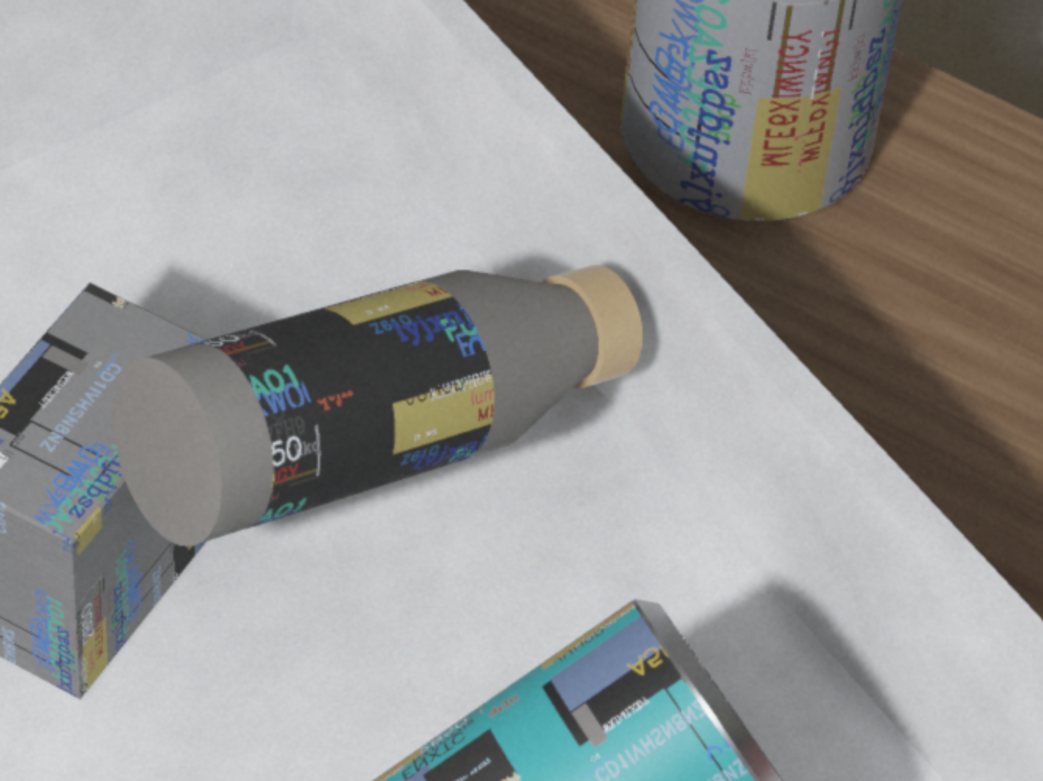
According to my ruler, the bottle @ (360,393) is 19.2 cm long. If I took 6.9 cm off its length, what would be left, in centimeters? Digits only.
12.3
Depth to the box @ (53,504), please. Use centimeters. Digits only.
120.5
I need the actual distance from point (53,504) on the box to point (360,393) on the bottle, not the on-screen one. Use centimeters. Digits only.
10.7
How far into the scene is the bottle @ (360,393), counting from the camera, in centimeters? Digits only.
119.5
